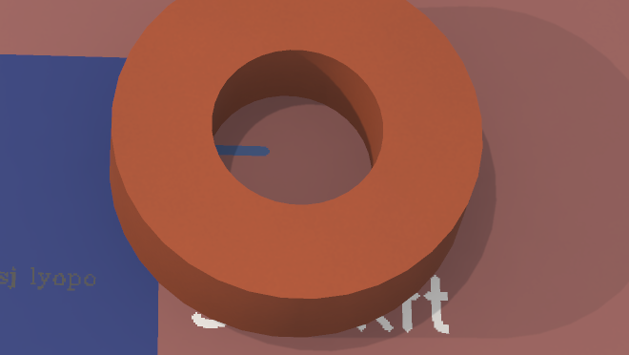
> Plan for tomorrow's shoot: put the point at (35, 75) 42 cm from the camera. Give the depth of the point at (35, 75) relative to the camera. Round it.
Roughly 48 cm.
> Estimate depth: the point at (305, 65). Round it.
Roughly 47 cm.
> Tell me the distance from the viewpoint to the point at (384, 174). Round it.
Roughly 46 cm.
